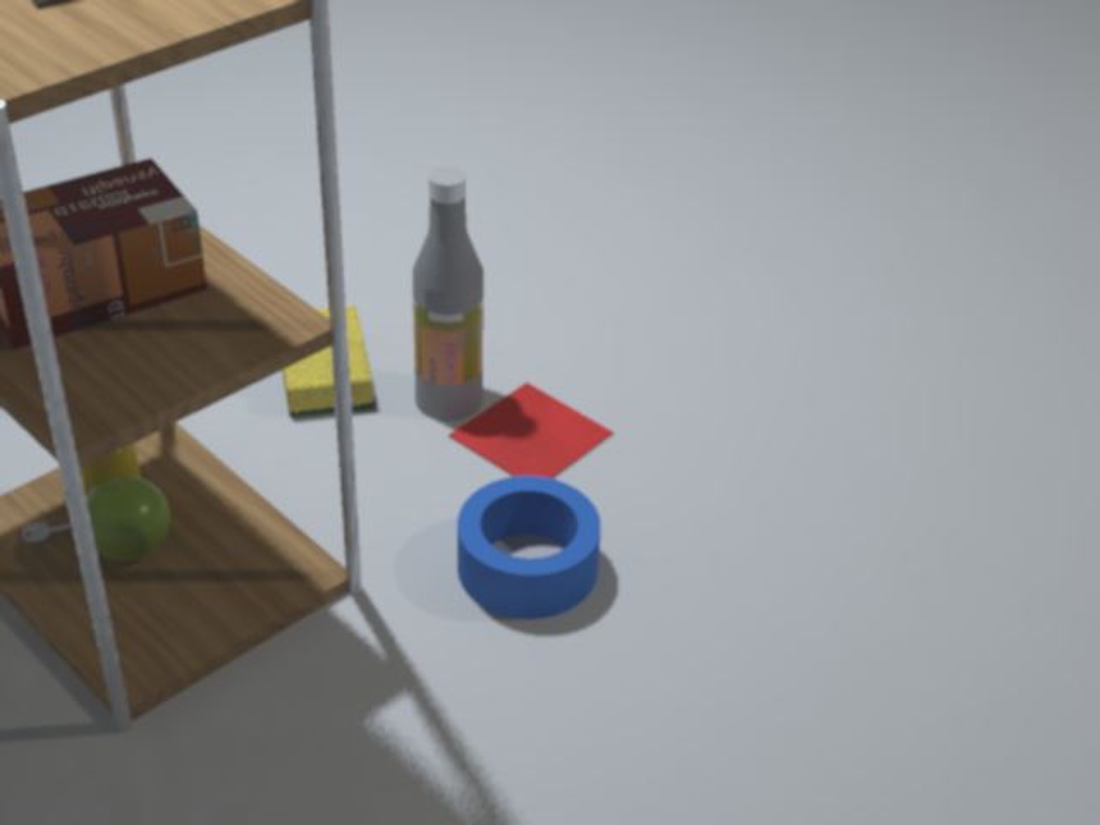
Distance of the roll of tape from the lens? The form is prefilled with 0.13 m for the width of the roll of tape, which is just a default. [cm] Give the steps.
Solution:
True span ≈ 10.7 cm
Edges: (458, 547), (598, 547)
Span in pixels = 598 − 458 = 140 px
Focal length ≈ 1580 px
Depth = focal length × true span ÷ span in pixels = 1580 × 10.7 ÷ 140 = 120.8 cm
